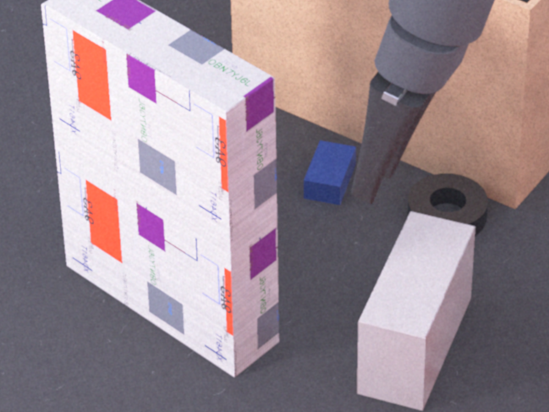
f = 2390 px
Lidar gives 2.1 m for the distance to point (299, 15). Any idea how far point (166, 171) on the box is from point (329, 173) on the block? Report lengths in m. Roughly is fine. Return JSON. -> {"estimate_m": 0.3}
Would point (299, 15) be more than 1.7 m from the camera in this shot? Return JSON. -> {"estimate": true}
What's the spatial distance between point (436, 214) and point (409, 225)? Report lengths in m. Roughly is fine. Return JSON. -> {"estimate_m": 0.1}
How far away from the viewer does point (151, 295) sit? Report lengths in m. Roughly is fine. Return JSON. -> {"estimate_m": 2}
